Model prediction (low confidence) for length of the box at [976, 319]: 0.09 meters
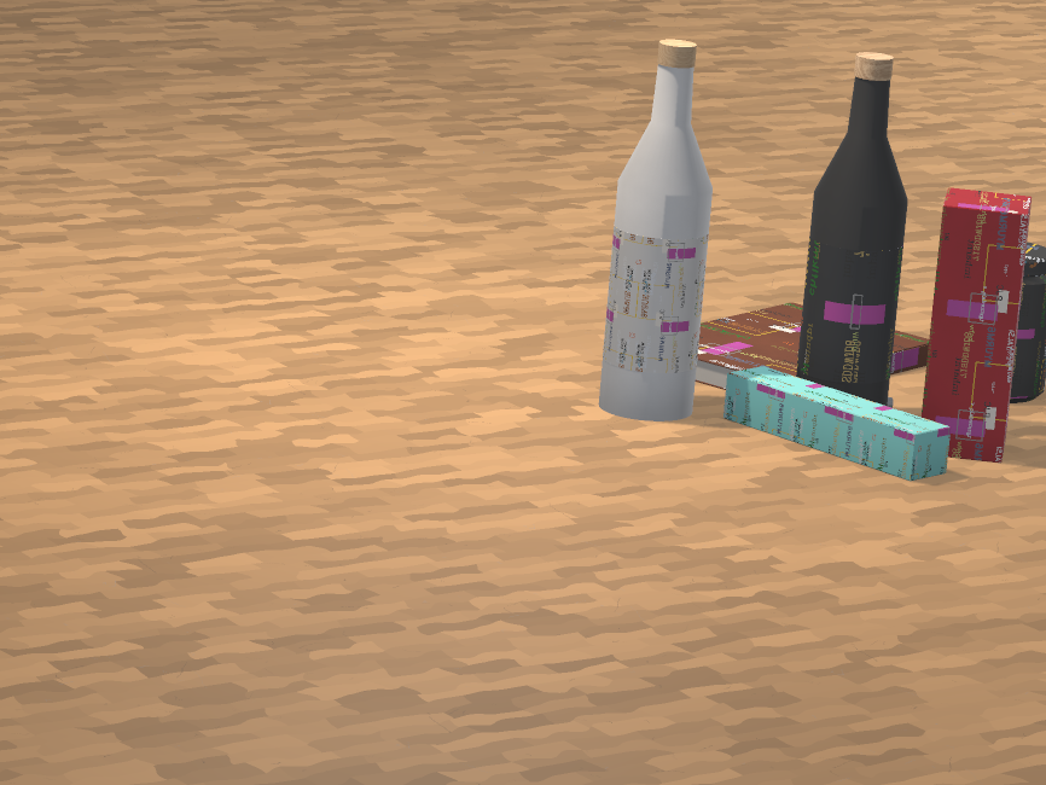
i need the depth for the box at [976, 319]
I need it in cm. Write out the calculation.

Real size ~ 21.3 cm
Edges: (959, 458), (988, 192)
Apparent size = sqrt((988 - 959)**2 + (458 - 192)**2) = 268 px
Focal length ~ 4670 px
Distance from the camera = focal length * real size / apparent size = 4670 * 21.3 / 268 = 371.2 cm
